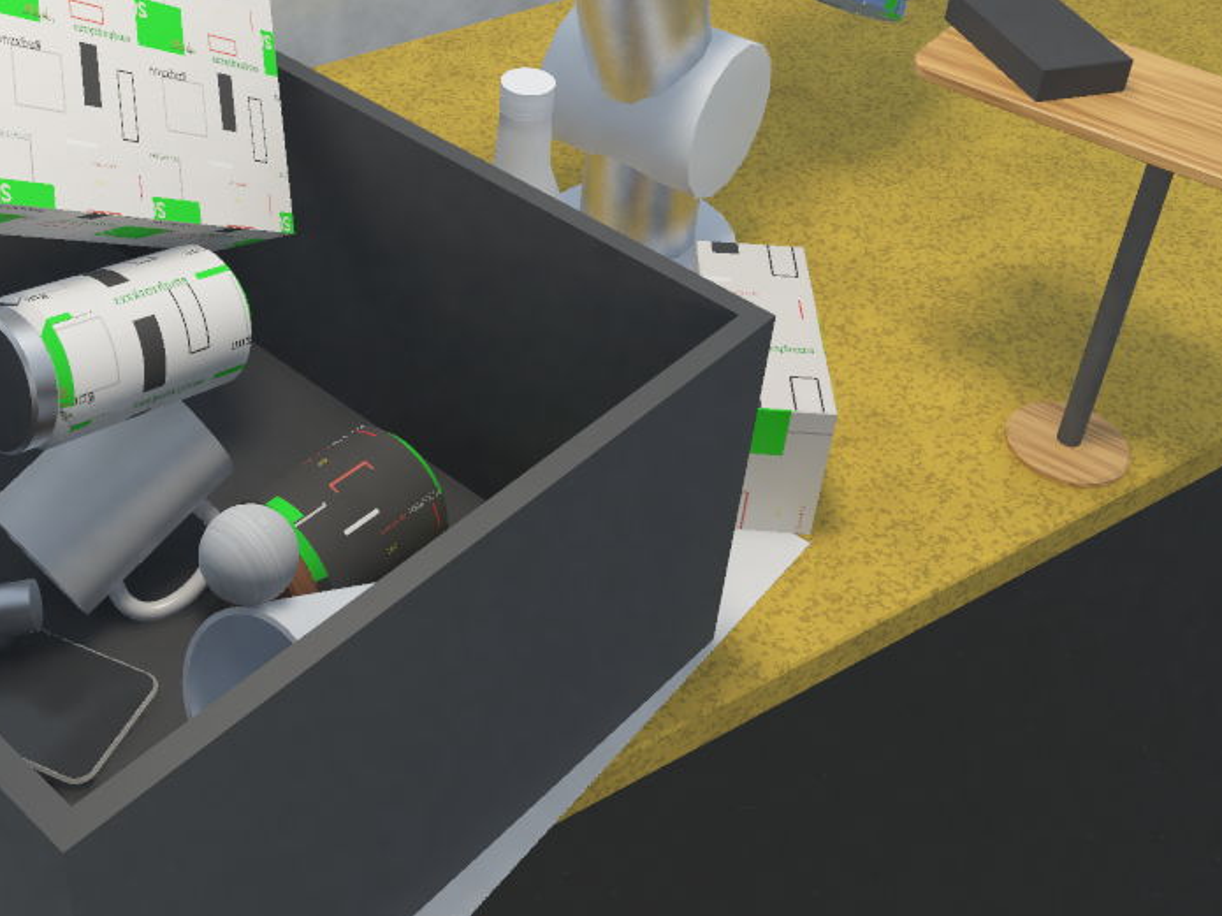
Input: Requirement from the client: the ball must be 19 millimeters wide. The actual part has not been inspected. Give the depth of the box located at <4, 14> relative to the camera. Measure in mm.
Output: ~754 millimeters
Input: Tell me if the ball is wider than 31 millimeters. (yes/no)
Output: yes
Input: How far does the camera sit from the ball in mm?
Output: ~695 millimeters
